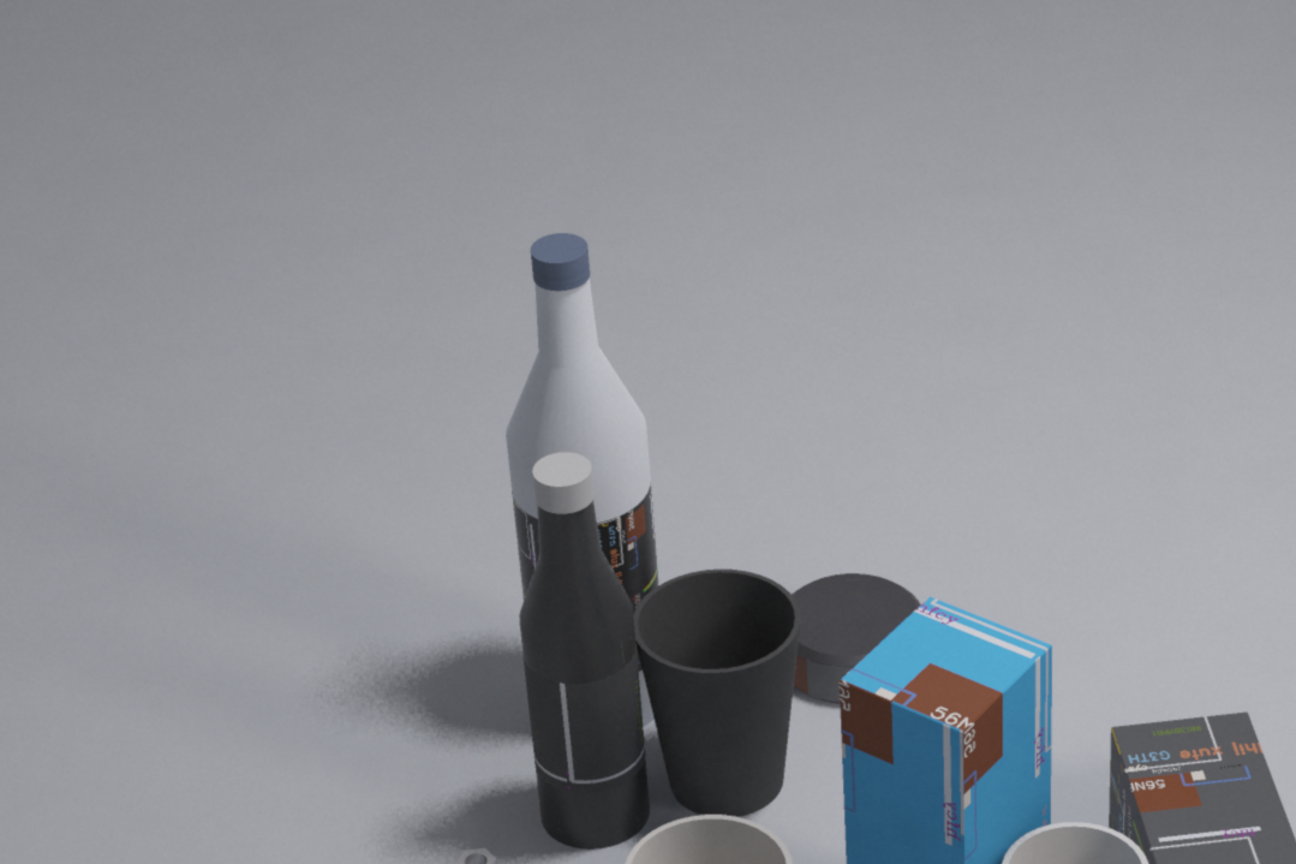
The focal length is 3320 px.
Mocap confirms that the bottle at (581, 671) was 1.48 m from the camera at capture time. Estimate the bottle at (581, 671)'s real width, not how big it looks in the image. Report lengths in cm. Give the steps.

Depth = 148.0 cm (as stated)
Opposite edges: (523, 656), (636, 644)
Span in the image = √((636 − 523)² + (656 − 644)²) = 114 px
Real span = depth × span in the image ÷ focal length = 148.0 × 114 ÷ 3320 = 5.1 cm
